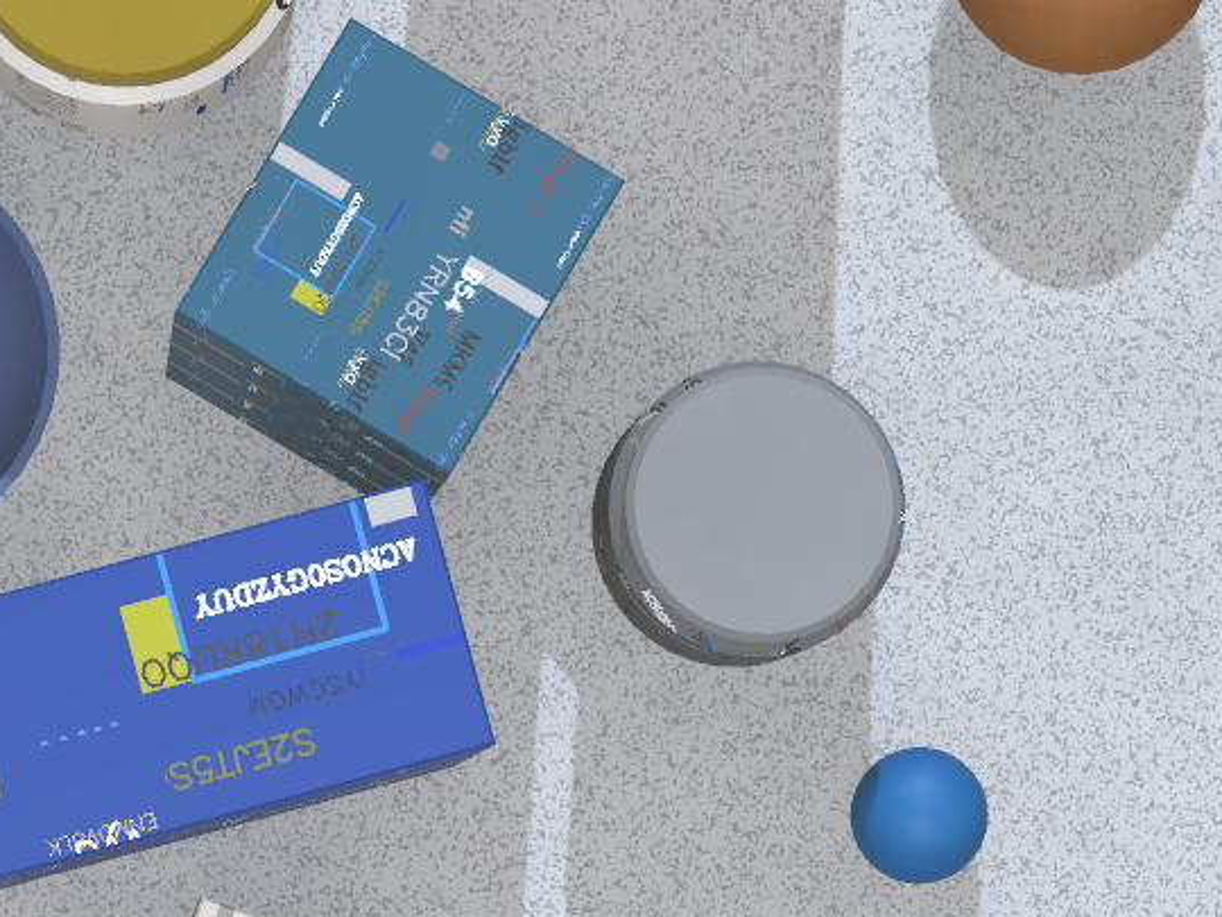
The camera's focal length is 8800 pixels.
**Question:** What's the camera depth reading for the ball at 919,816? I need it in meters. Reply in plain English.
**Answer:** Seen from the camera, the ball at 919,816 lies at a depth of 2.13m.

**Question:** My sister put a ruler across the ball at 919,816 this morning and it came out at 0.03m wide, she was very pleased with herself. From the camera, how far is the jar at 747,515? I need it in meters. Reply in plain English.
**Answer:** The z-distance from the camera to the jar at 747,515 is 1.89m.

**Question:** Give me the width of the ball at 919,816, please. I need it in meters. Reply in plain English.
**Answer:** Measured across, the ball at 919,816 comes to 0.03m.

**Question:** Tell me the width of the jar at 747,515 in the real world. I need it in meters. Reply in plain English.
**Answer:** Measured across, the jar at 747,515 comes to 0.07m.

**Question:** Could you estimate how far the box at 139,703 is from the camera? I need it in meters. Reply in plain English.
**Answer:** The camera is separated from the box at 139,703 by 1.78m.

